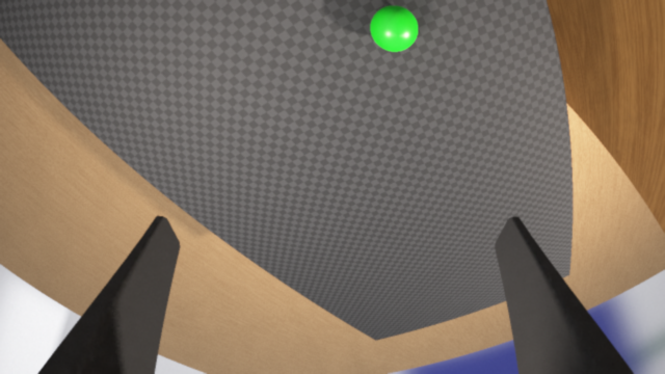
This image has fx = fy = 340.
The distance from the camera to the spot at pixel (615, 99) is 68.7 cm.
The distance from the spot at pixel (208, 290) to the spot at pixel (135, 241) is 71.9 cm.
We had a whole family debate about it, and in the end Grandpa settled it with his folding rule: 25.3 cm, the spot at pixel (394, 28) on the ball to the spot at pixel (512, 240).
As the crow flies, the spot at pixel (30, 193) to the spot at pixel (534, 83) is 269.2 cm.
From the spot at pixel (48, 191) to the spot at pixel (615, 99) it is 283.9 cm.
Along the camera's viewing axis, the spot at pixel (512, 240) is 9.2 cm out.
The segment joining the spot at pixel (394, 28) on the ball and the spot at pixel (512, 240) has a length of 25.3 cm.
